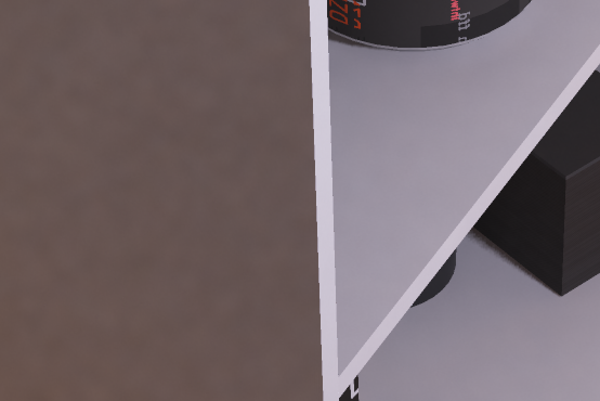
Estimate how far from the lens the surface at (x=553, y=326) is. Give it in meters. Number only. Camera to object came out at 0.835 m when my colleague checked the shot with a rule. 0.835
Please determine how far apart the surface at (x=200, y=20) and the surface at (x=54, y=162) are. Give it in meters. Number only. 0.066
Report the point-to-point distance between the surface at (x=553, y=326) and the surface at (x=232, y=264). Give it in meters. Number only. 0.229
